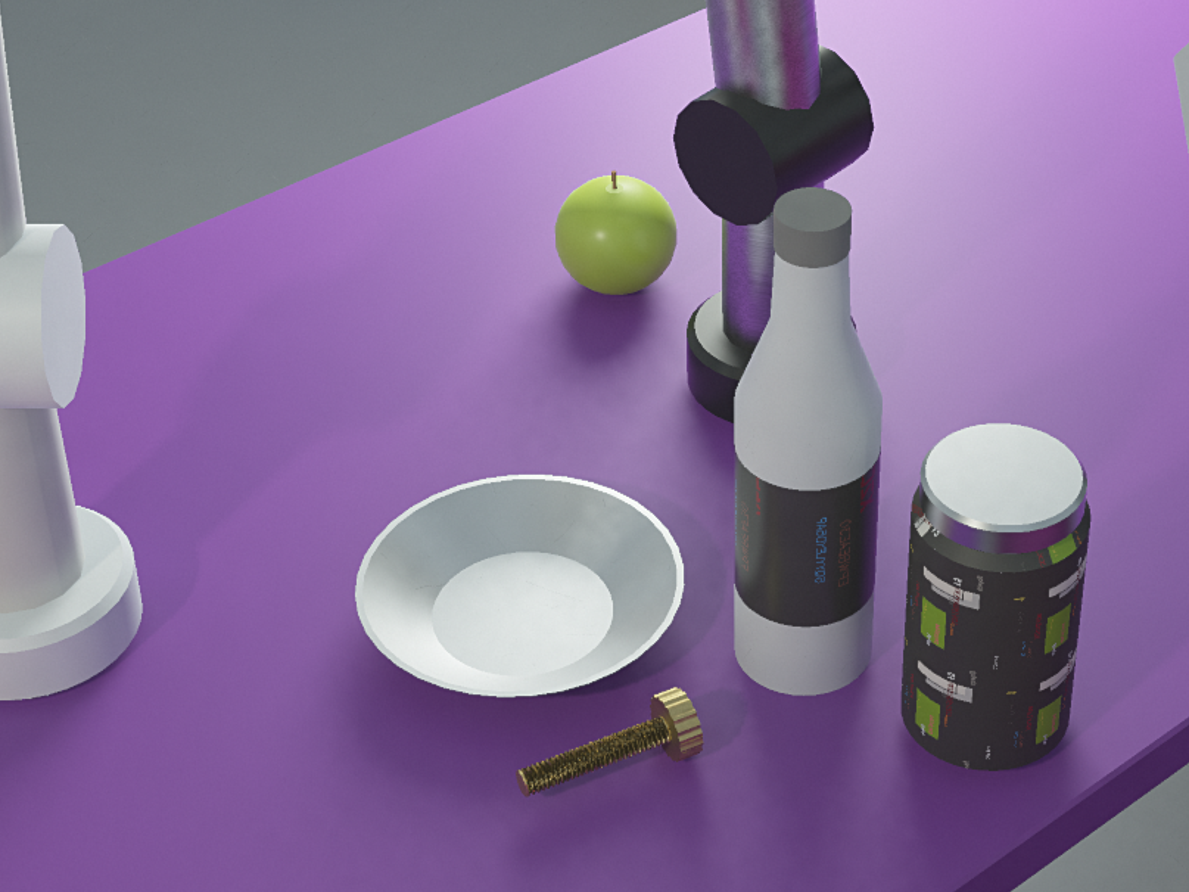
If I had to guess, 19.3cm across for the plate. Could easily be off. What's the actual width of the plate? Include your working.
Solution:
Depth: about 116.3 cm
Opposite edges: (357, 586), (682, 586)
Span in the image = 682 - 357 = 325 px
Focal length: about 2680 px
True span = depth * span in the image / focal length = 116.3 * 325 / 2680 = 14.1 cm
